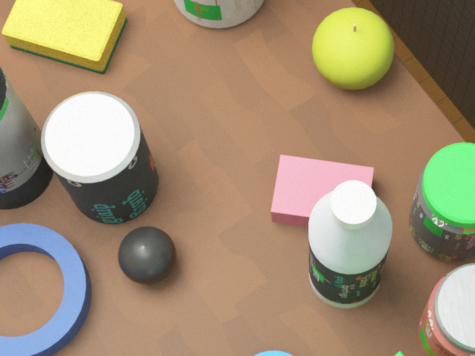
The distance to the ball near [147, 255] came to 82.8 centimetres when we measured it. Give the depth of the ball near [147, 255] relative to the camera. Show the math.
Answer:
Depth ≈ 82.8 cm (from the question)
Answer: 82.8 cm
